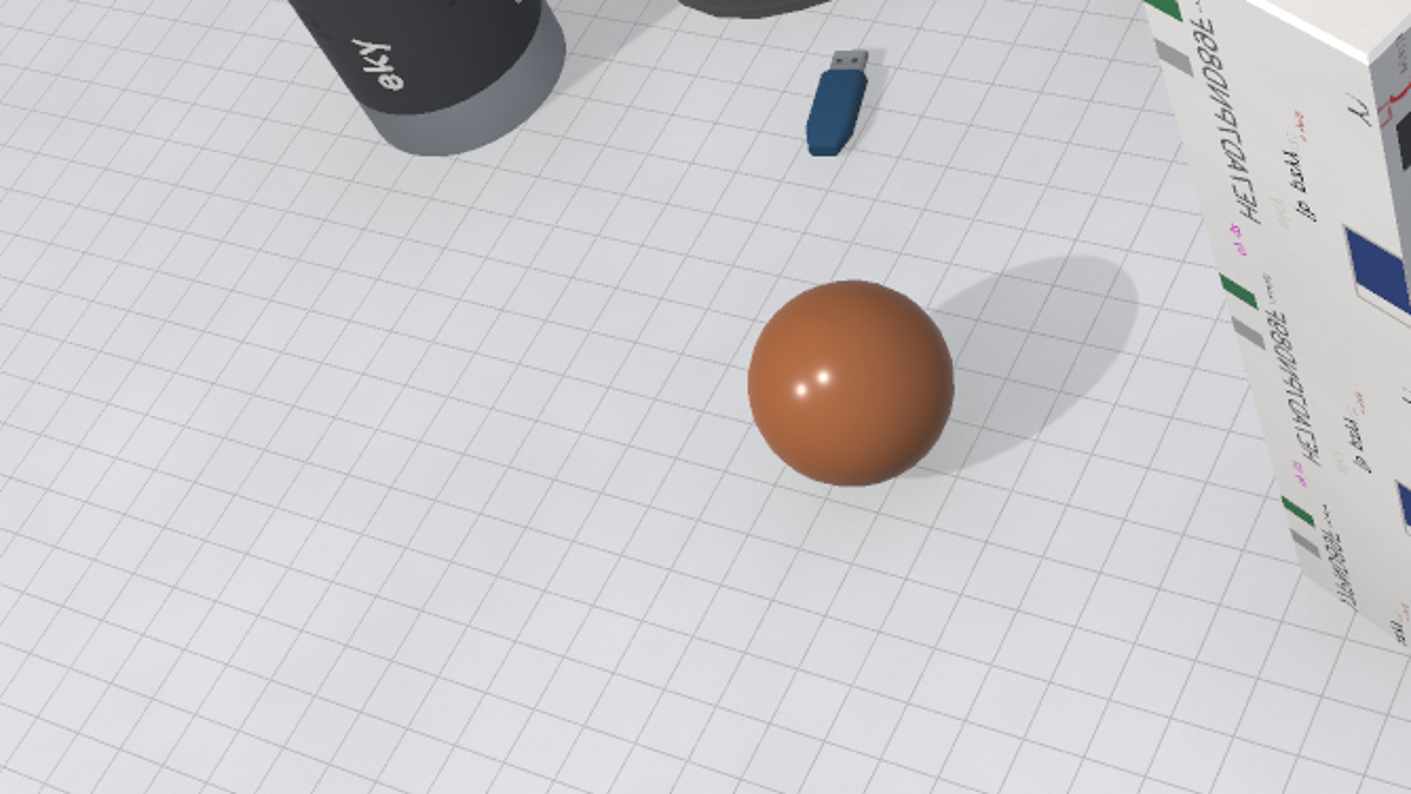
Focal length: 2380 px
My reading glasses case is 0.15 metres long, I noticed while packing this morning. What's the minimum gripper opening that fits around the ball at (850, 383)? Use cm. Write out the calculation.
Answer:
Distance from the camera: about 44.8 cm
Edge pixels: (748, 384), (953, 384)
Span in the image = 953 - 748 = 205 px
Actual span = distance from the camera * span in the image / focal length = 44.8 * 205 / 2380 = 3.9 cm
